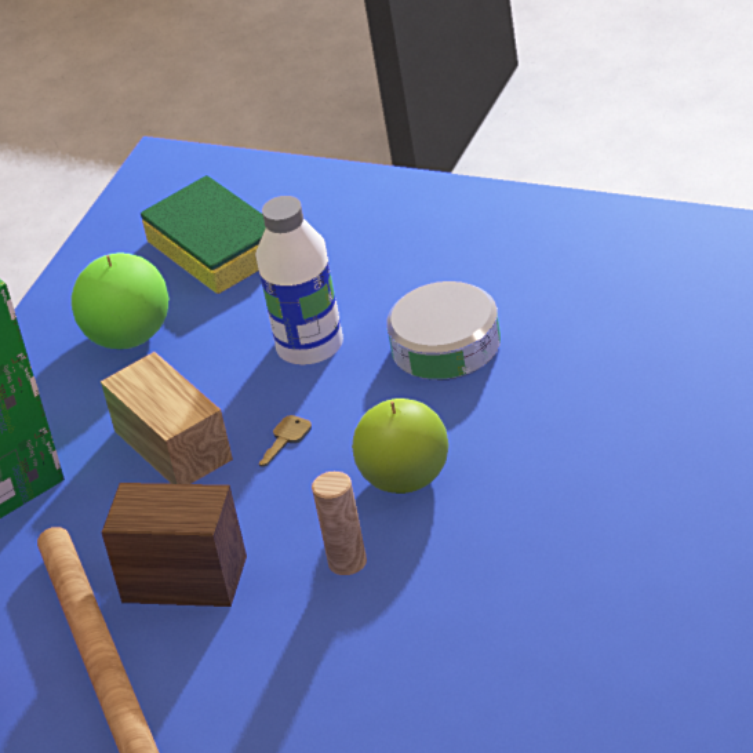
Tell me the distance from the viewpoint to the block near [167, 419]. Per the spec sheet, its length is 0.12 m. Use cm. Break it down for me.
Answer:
Actual size = 12.0 cm, as given
Edges: (116, 373), (217, 466)
Size in pixels = √((217 - 116)² + (466 - 373)²) = 137 px
Focal length ≈ 2730 px
Depth = focal length · actual size / size in pixels = 2730 · 12.0 / 137 = 239.1 cm
